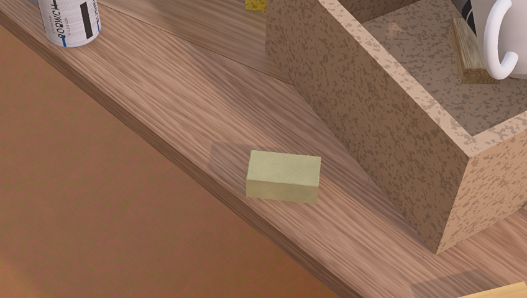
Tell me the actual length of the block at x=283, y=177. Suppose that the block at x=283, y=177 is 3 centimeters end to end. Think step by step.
True span ≈ 3.0 cm (your figure)
So the length is 3.0 cm.
